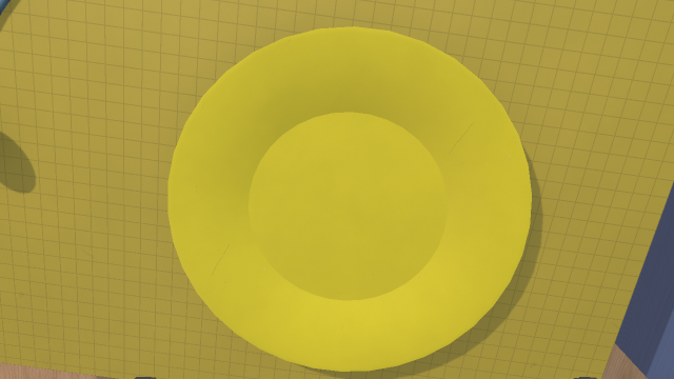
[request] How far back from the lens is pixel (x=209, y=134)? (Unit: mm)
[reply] 266 mm
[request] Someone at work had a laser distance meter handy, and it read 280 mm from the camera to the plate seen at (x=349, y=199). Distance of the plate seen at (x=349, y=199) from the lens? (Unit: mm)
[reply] 280 mm
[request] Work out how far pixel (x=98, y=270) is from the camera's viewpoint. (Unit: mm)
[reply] 305 mm
